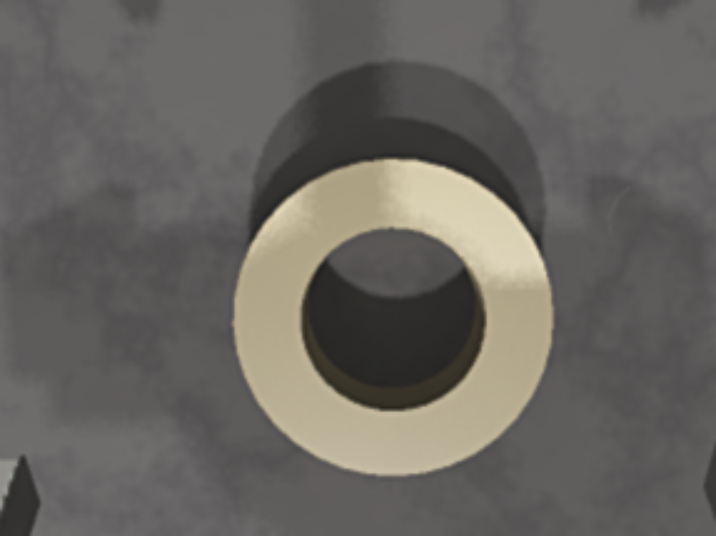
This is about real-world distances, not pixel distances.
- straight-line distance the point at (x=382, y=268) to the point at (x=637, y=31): 2.5in
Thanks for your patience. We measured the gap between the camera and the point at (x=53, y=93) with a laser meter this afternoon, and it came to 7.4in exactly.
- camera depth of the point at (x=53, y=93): 7.4in
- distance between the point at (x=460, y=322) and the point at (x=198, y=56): 2.8in
